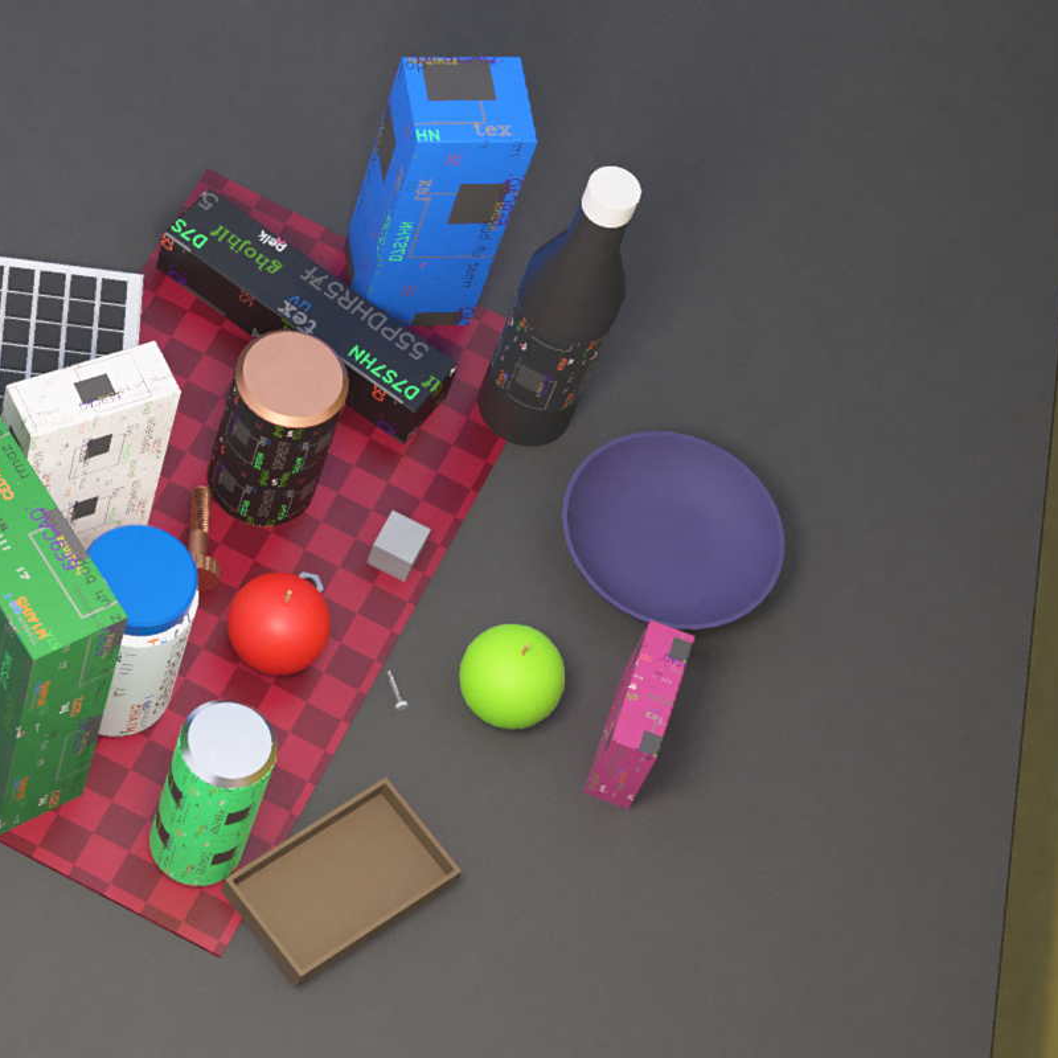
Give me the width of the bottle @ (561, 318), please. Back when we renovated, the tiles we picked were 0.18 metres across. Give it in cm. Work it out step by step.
Distance ~ 204.9 cm
Opposite edges: (520, 287), (612, 324)
Size in pixels = sqrt((612 - 520)**2 + (324 - 287)**2) = 99 px
Focal length ~ 3510 px
True size = distance * size in pixels / focal length = 204.9 * 99 / 3510 = 5.8 cm
